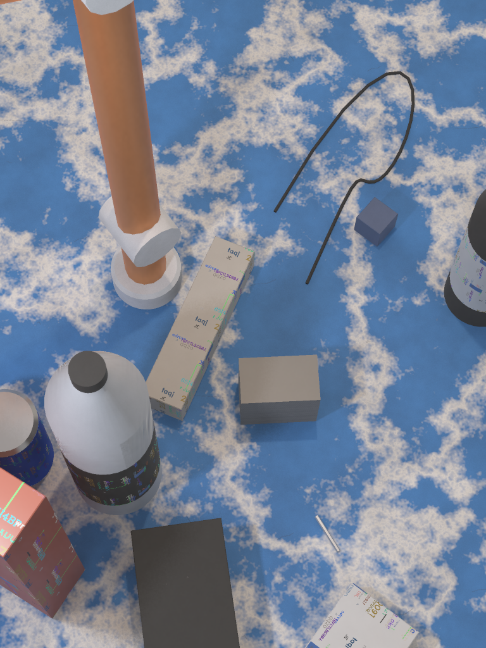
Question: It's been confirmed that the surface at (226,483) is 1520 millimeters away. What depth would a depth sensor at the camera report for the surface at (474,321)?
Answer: 1583 millimeters

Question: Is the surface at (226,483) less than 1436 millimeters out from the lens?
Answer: no

